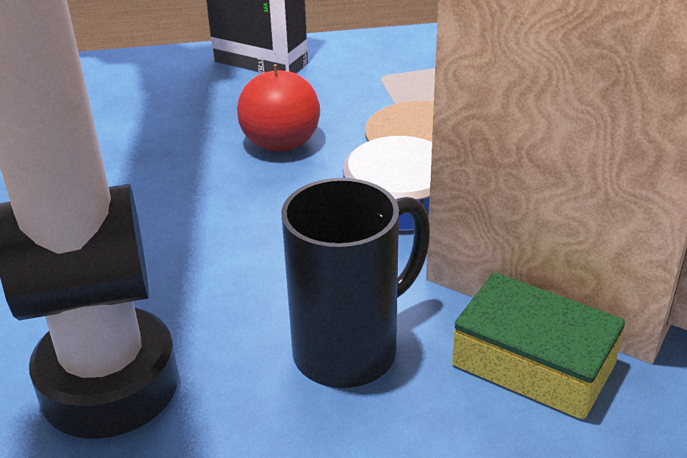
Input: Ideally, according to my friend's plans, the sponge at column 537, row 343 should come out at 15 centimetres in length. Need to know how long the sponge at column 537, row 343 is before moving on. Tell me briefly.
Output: Along its longest axis, the sponge at column 537, row 343 measures 9.2 centimetres.
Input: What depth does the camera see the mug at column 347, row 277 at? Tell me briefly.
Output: The z-distance from the camera to the mug at column 347, row 277 is 48.2 centimetres.
